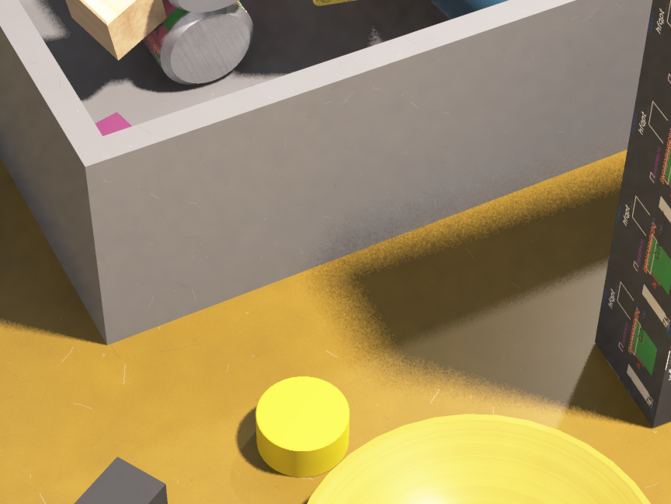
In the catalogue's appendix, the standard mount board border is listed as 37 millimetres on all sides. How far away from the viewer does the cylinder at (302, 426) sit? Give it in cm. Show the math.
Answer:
Actual size ≈ 4.1 cm
Opposite edges: (256, 426), (349, 426)
Apparent size = 349 − 256 = 93 px
Focal length ≈ 1980 px
Distance = focal length × actual size / apparent size = 1980 × 4.1 / 93 = 87.3 cm
